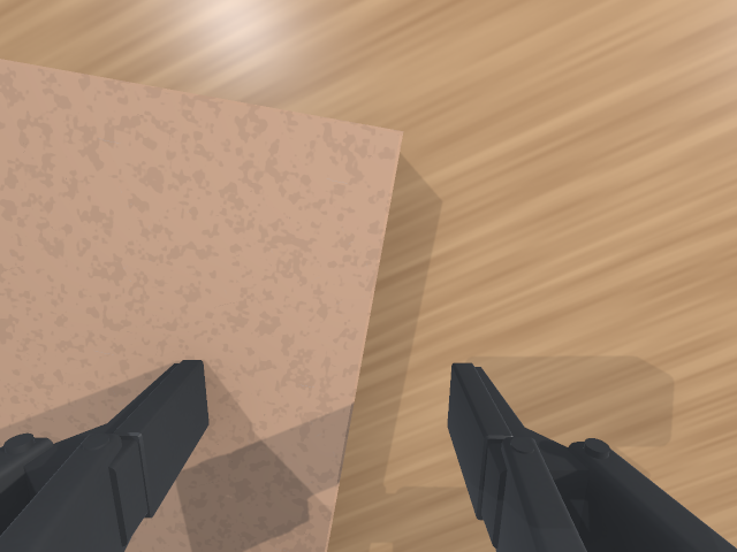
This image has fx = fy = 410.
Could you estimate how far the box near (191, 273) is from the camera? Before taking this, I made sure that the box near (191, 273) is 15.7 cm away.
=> 15.7 cm
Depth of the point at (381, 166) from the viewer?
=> 14.7 cm
